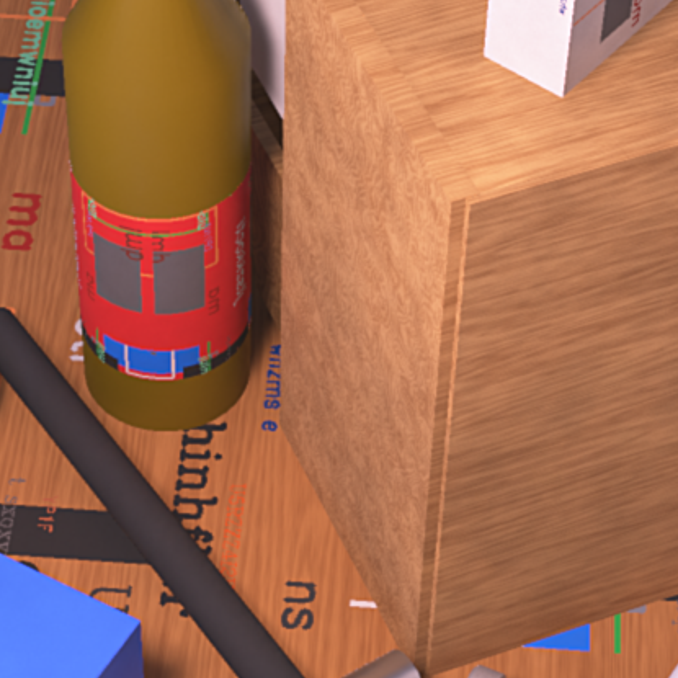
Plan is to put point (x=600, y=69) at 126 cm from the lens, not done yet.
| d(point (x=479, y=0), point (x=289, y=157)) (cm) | 14.5 |
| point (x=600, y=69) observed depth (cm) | 108.1 |
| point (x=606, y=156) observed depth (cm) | 104.6 |
